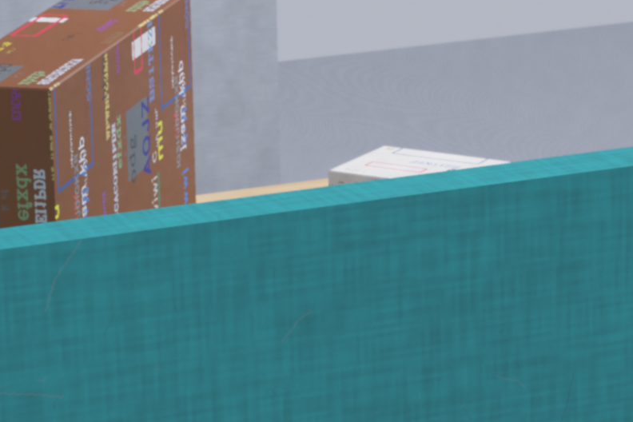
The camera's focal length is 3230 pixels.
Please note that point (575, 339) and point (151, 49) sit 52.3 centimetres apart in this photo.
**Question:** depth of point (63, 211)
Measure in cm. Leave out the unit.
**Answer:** 117.2

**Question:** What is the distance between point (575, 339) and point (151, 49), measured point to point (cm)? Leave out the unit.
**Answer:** 52.3

